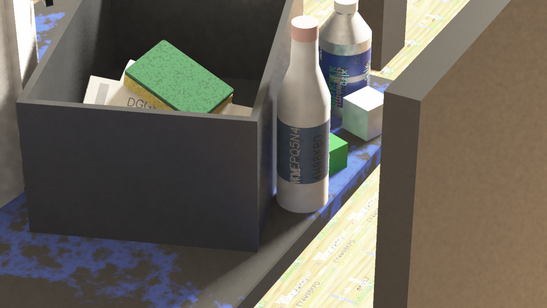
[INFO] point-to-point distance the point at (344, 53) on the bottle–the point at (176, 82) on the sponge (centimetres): 25
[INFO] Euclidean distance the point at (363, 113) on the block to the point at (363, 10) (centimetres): 178
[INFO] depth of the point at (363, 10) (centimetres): 354
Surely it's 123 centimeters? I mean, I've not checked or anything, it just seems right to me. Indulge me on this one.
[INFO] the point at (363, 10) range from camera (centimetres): 354
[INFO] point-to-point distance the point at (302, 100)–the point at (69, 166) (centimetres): 26
